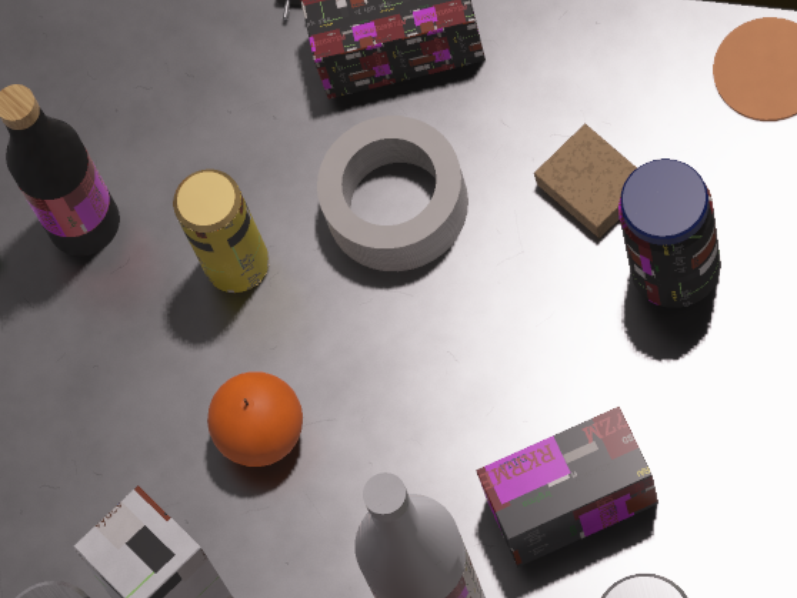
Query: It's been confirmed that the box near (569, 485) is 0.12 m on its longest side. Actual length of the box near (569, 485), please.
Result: 0.12 m.
